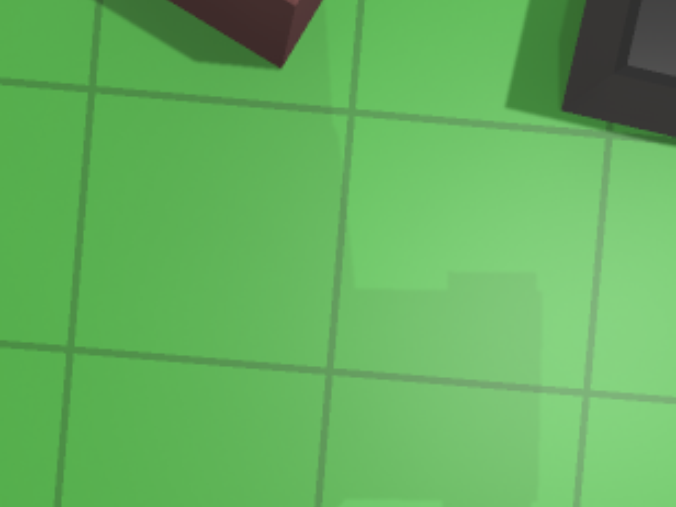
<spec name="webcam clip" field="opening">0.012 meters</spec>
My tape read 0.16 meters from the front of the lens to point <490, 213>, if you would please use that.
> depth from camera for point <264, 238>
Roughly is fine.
0.16 meters
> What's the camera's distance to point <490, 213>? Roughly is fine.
0.16 meters
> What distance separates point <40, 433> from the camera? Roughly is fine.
0.15 meters
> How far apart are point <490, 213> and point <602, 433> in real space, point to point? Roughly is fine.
0.03 meters
